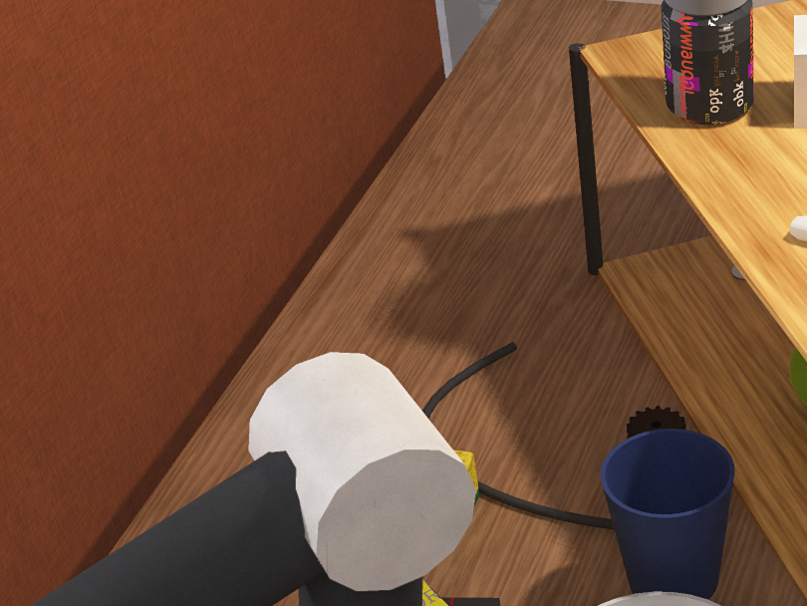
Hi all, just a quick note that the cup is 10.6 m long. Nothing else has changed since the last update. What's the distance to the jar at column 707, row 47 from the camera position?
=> 120.6 centimetres
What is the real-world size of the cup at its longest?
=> About 10.6 centimetres, going by the photo. Is 10.6 m a typo?
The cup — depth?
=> 118.2 centimetres
